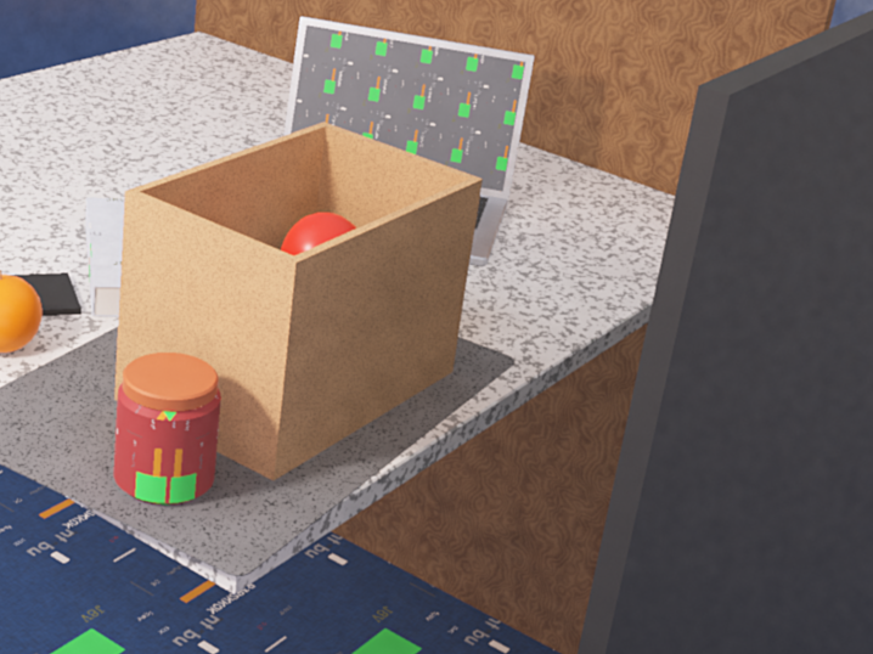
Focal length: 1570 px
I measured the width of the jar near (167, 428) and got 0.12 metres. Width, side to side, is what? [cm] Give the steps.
True size ≈ 12.0 cm (given)
So the width is 12.0 cm.
